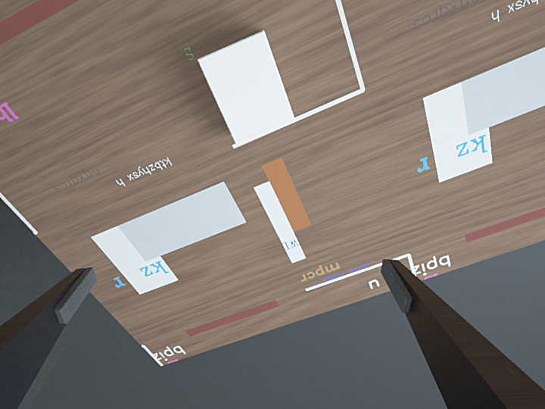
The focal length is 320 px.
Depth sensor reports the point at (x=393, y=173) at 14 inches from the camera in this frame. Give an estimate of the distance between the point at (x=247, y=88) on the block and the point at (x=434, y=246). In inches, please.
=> 11.9 inches
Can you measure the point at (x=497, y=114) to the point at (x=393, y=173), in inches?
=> I get 4.6 inches.
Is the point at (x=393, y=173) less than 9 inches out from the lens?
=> No
